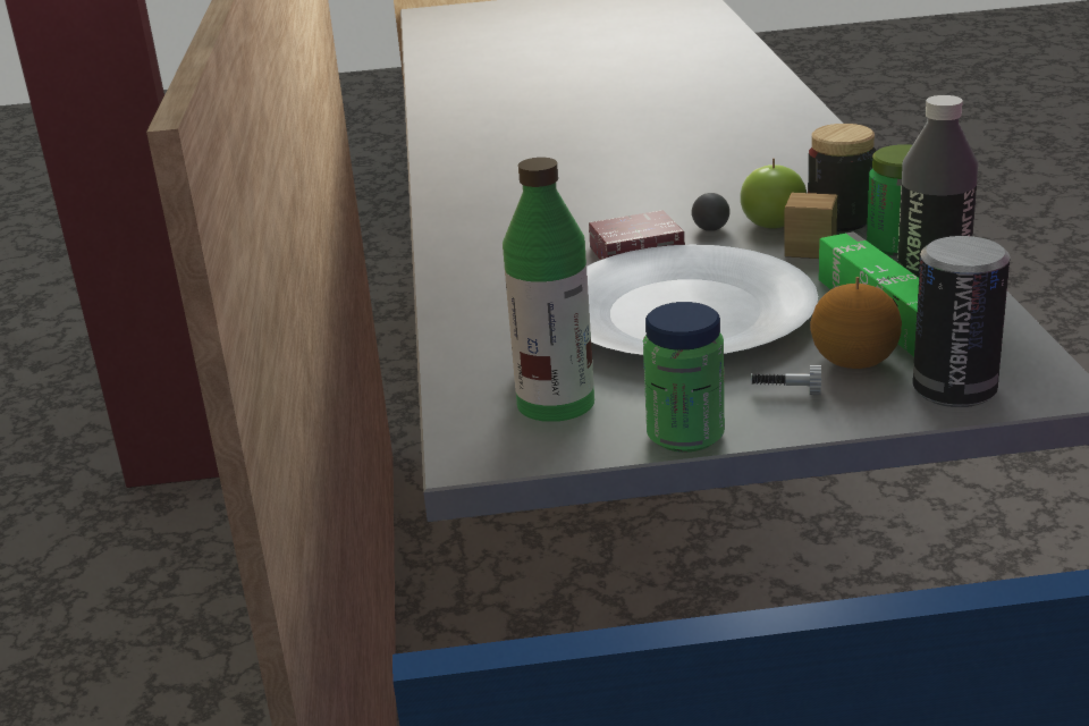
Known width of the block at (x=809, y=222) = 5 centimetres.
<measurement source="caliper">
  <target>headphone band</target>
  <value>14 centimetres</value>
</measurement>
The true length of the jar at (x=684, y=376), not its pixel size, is 12 centimetres.
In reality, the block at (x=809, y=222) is 5 centimetres wide.
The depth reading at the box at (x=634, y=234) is 141 centimetres.
